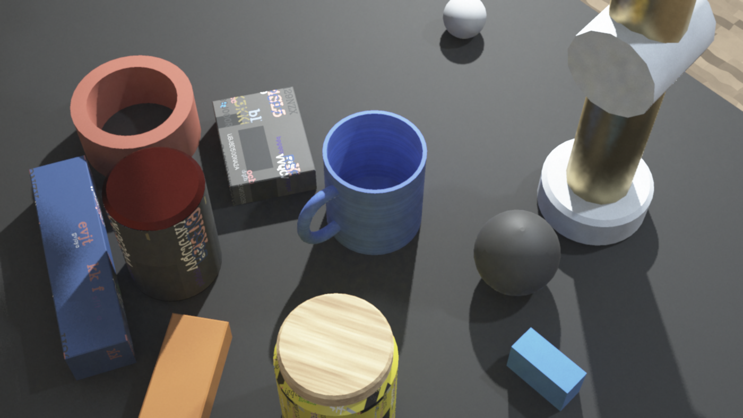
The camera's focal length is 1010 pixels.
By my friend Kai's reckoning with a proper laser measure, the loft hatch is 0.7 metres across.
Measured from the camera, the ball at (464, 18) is 0.924 metres away.
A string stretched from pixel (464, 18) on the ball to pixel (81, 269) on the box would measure 0.408 metres.
